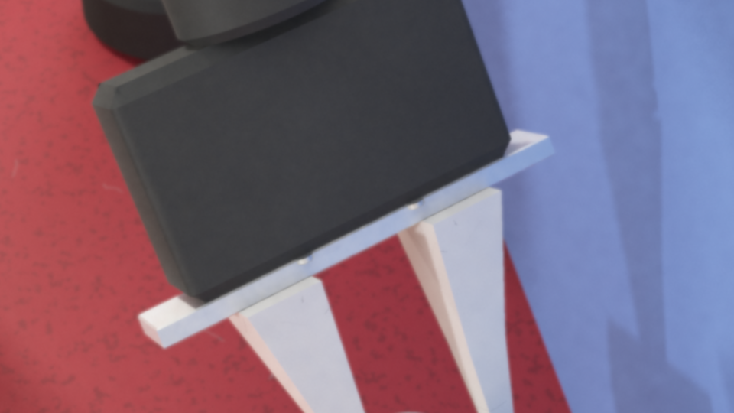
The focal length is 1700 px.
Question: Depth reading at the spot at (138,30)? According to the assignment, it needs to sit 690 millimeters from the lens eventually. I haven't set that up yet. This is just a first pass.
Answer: It's roughly 767 millimeters from the lens.

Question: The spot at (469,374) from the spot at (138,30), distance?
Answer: My estimate is 343 millimeters.

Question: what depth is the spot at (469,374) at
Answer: I'd say 476 millimeters.

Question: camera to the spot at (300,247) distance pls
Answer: Estimated at 440 millimeters.

